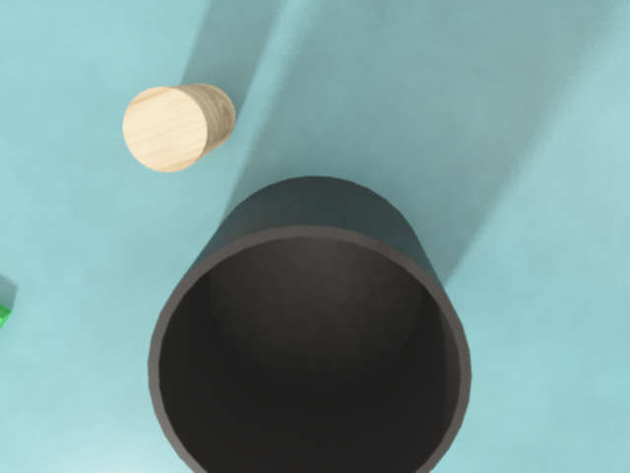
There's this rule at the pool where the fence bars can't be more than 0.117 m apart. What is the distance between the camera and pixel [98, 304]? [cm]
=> It's 24.3 cm away.
